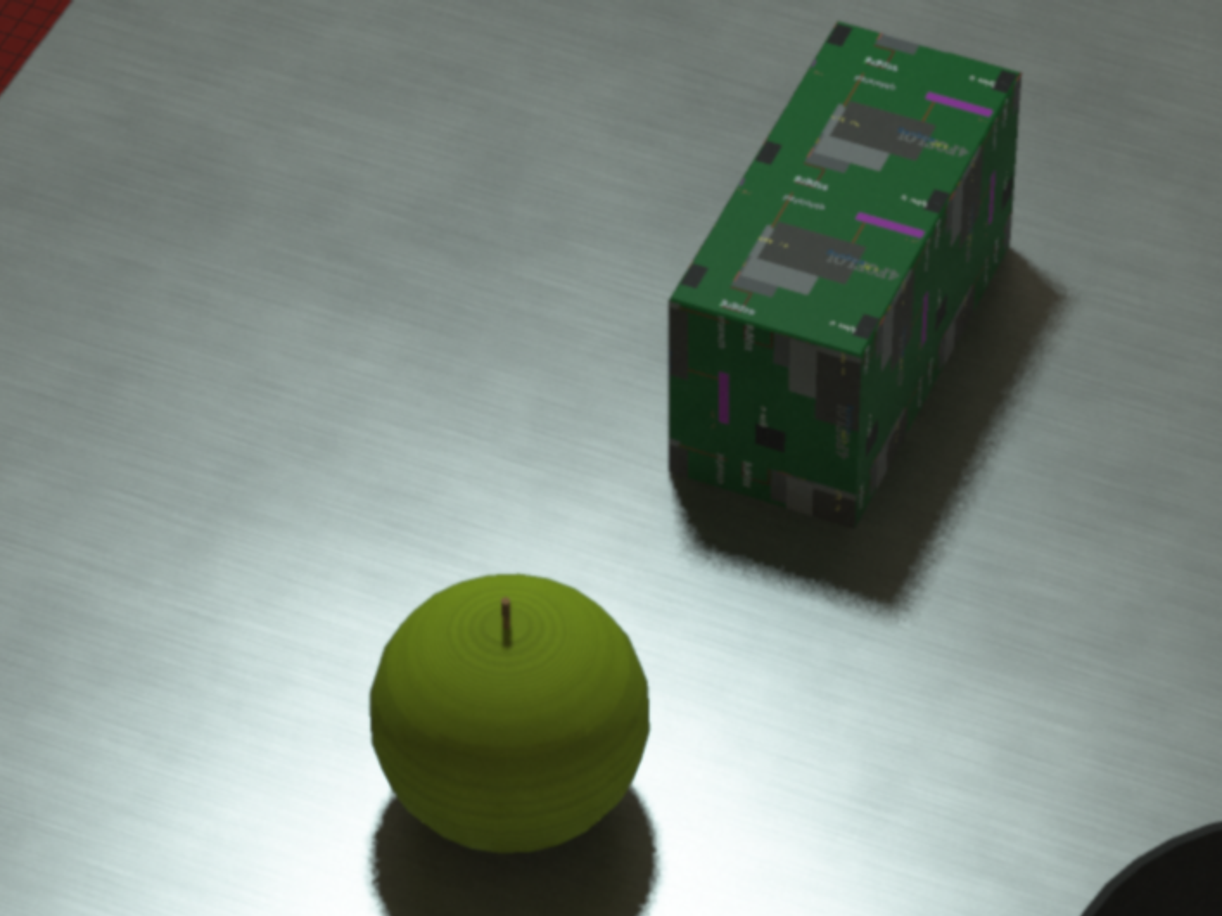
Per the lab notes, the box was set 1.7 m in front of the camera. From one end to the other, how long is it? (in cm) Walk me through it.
Depth = 170.0 cm (your figure)
Opposite edges: (721, 488), (957, 55)
Size in the image = sqrt((957 - 721)^2 + (488 - 55)^2) = 493 px
Focal length ≈ 5060 px
Actual size = depth * size in the image / focal length = 170.0 * 493 / 5060 = 16.6 cm
